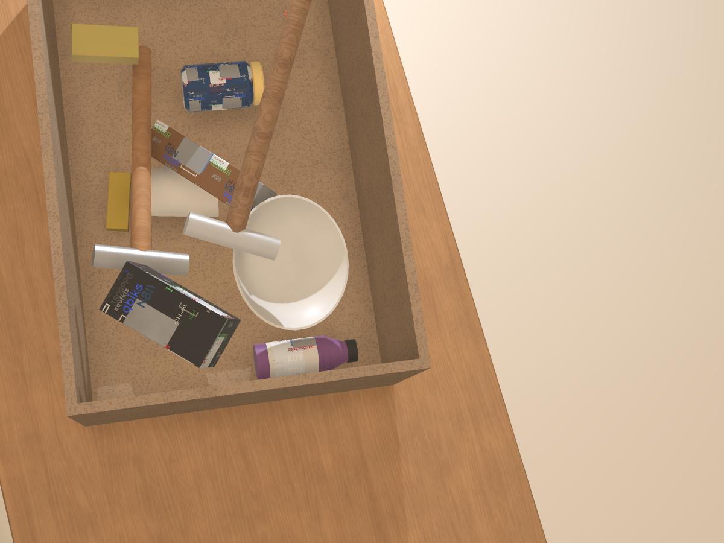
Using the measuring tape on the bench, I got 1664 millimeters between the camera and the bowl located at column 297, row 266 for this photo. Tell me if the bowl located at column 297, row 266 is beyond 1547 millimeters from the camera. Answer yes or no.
yes
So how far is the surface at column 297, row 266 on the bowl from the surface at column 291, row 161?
about 230 millimeters
